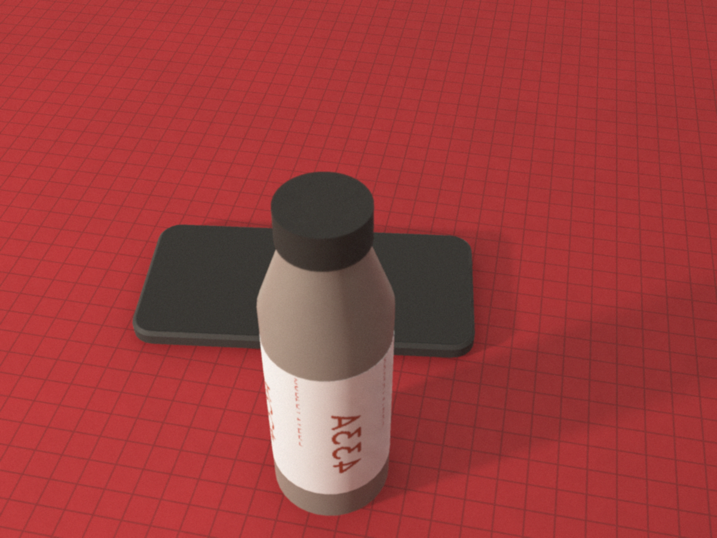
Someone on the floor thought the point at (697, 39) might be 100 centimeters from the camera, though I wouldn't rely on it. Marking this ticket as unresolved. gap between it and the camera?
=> Approximately 58.7 centimeters
